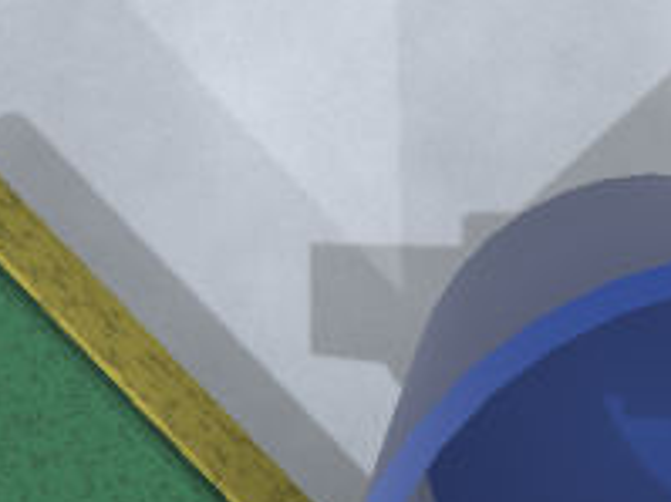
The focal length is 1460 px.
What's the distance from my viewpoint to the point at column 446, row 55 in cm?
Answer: 23.7
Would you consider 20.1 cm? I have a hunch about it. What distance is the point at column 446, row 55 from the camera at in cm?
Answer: 23.7
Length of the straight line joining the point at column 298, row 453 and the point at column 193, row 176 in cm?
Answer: 4.9
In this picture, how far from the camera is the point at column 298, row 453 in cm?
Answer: 24.7
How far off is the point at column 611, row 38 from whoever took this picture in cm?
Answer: 23.4
